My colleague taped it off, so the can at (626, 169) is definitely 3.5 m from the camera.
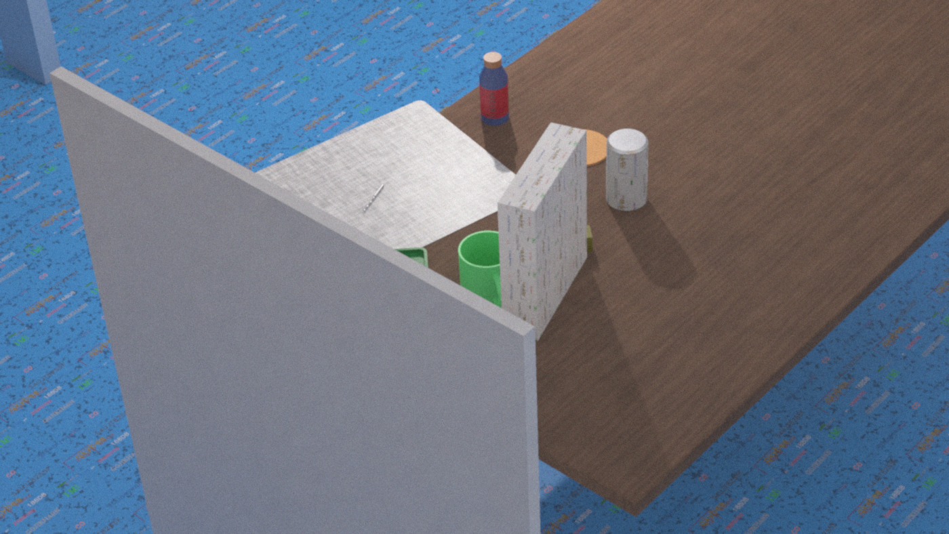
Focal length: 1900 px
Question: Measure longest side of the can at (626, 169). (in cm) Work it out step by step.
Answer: Distance ≈ 350.0 cm (your figure)
Edge pixels: (627, 129), (627, 211)
Apparent size = 211 − 129 = 82 px
Physical size = distance × apparent size ÷ focal length = 350.0 × 82 ÷ 1900 = 15.1 cm
